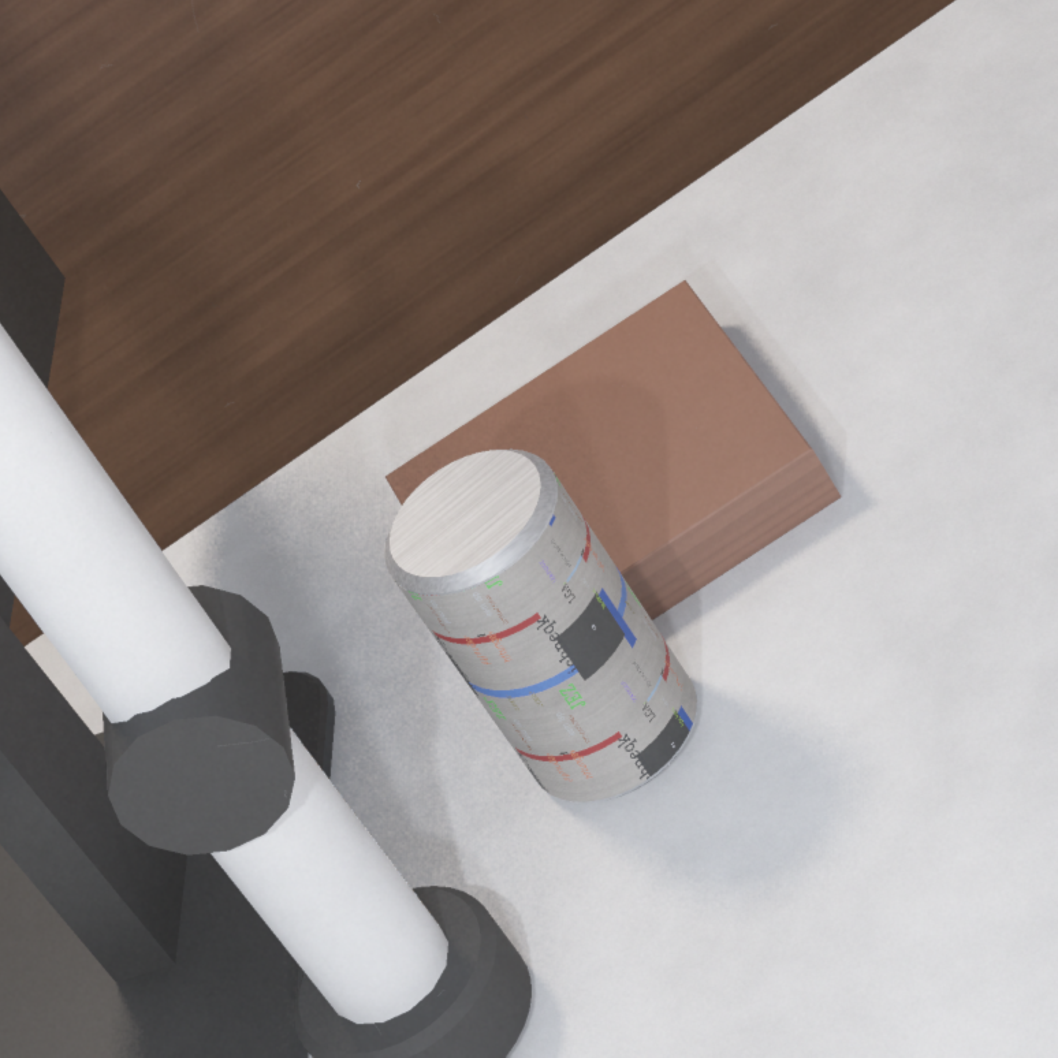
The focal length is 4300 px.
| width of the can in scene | 7 cm |
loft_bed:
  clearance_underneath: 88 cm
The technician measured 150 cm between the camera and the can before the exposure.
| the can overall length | 14 cm |
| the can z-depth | 150 cm |
